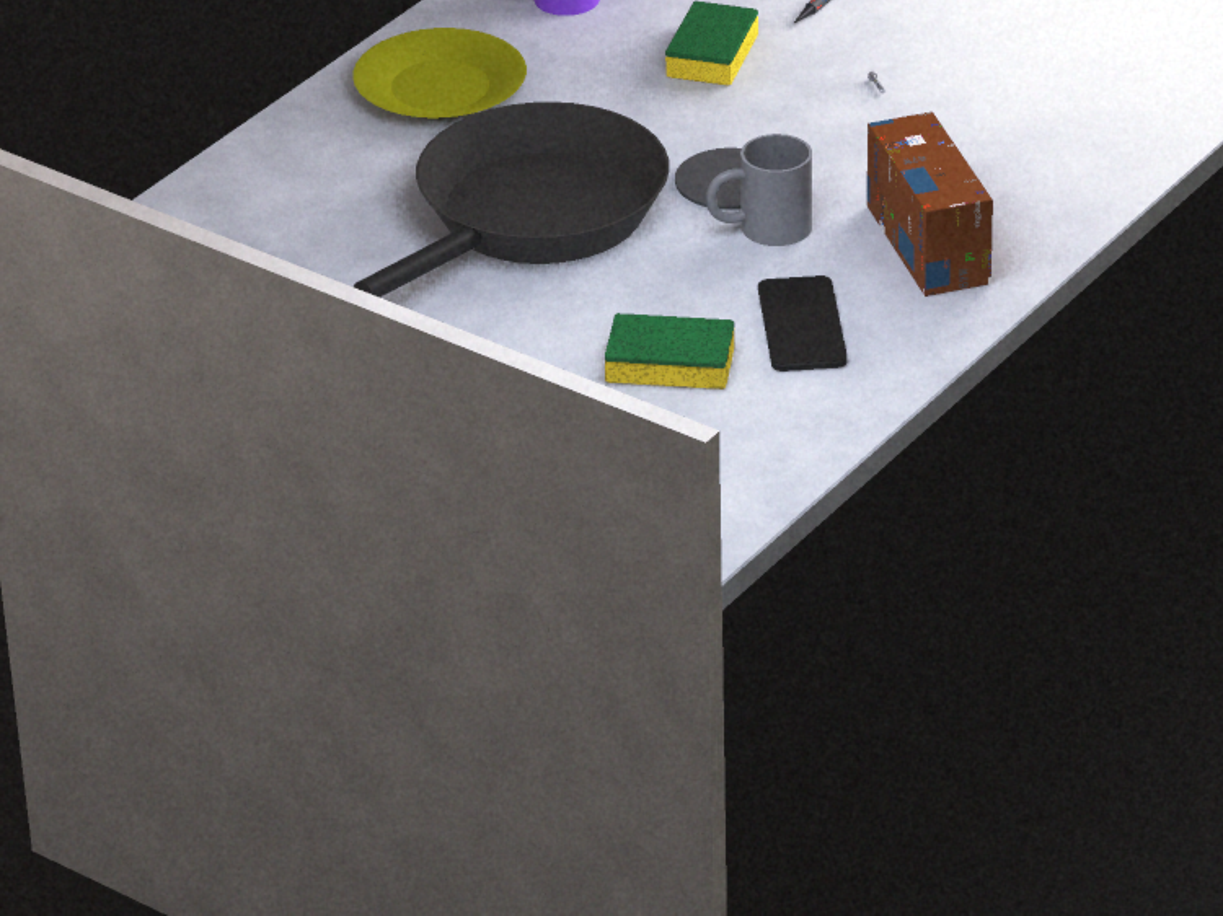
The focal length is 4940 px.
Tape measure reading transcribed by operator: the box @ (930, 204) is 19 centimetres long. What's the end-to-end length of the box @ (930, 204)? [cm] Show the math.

Actual size = 19.0 cm (from the question)
Answer: 19.0 cm
